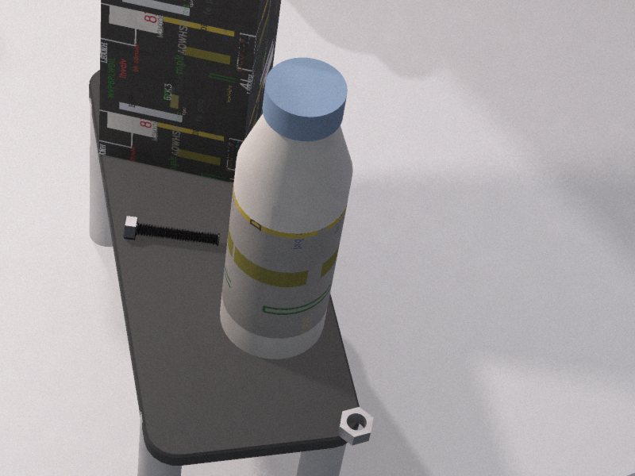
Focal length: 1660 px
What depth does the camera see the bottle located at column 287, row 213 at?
Depth: 24.6 inches.
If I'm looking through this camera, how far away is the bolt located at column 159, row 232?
Depth: 28.6 inches.
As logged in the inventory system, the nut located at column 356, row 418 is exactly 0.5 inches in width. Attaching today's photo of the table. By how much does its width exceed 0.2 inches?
It works out to 0.3 inches.
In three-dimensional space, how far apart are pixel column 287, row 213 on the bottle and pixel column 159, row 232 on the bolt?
It comes to 4.6 inches.
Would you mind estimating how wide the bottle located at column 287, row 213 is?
1.7 inches wide.
